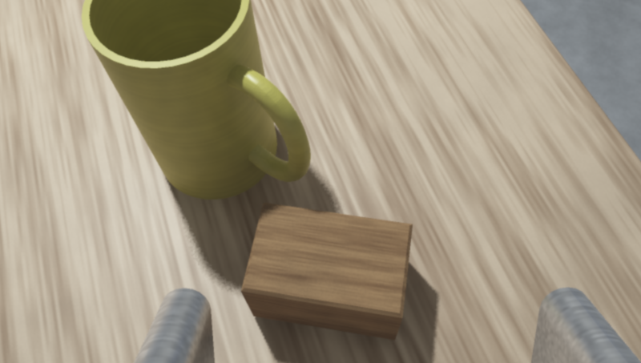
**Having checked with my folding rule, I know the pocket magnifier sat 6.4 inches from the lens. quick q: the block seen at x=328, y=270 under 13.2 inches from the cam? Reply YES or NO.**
YES

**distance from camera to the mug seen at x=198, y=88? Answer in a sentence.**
Along the camera's viewing axis, the mug seen at x=198, y=88 is 9 inches out.

